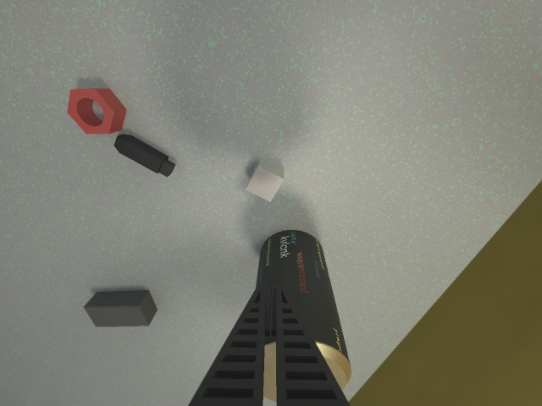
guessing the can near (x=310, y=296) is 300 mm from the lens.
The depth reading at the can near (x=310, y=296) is 164 mm.
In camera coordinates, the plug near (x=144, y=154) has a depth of 197 mm.
